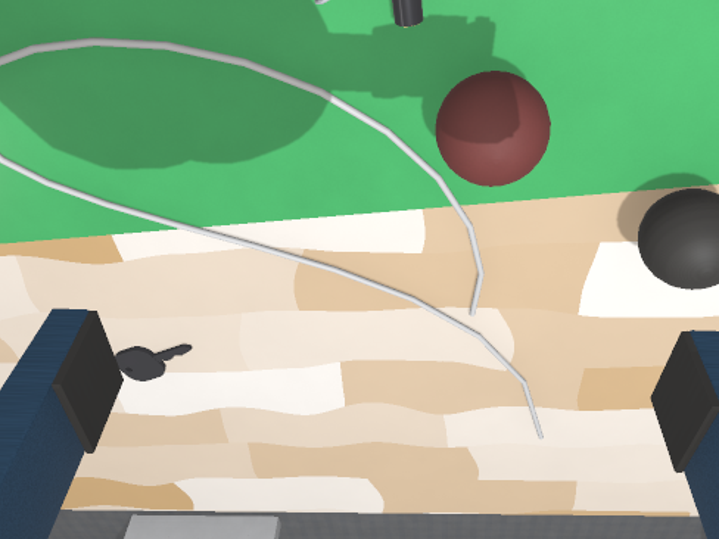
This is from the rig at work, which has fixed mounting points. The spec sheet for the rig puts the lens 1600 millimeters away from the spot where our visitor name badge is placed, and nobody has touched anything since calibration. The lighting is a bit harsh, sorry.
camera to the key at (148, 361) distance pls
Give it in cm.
38.7 centimeters
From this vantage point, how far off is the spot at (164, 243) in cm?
32.7 centimeters
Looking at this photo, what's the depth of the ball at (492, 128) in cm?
22.3 centimeters
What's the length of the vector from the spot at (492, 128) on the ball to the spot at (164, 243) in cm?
17.9 centimeters
